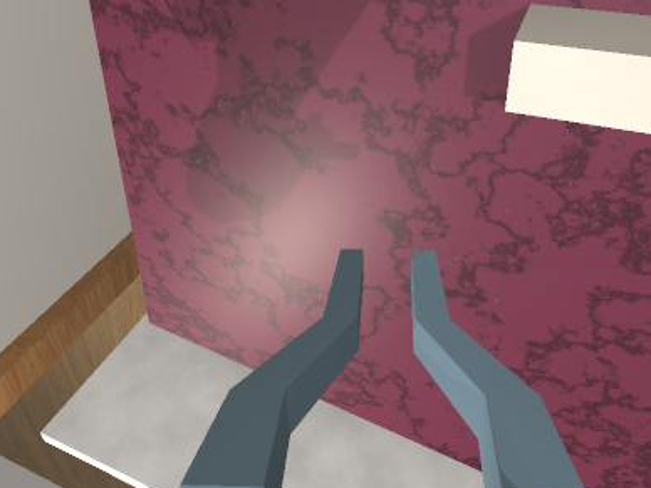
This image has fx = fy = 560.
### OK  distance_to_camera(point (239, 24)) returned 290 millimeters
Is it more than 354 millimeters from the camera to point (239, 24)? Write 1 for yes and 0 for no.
0

